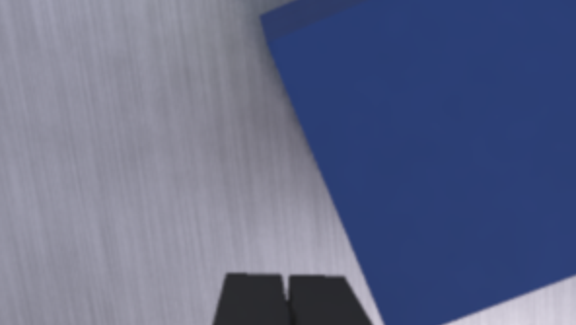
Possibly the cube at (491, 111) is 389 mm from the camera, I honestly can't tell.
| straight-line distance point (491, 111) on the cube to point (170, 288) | 92 mm |
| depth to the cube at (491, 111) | 119 mm |
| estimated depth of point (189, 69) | 168 mm |
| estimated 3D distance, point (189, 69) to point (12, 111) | 40 mm |
